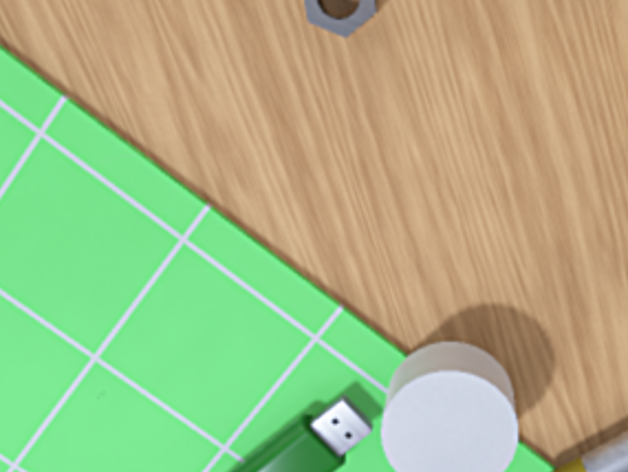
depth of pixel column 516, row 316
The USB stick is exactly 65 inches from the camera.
~9.1 inches
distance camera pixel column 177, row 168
~9.3 inches
